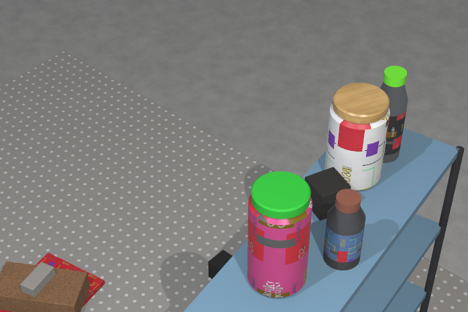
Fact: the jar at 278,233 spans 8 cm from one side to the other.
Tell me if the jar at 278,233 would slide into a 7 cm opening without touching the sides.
no
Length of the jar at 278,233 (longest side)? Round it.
18 cm
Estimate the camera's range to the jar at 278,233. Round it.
121 cm
